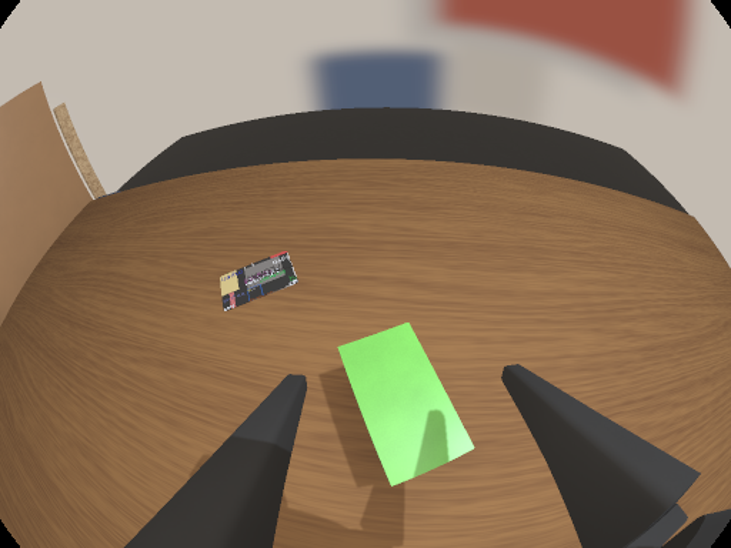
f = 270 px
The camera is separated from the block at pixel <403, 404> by 138 millimeters.
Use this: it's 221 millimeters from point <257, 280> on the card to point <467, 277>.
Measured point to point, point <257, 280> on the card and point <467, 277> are 221 millimeters apart.
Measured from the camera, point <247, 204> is 387 millimeters away.
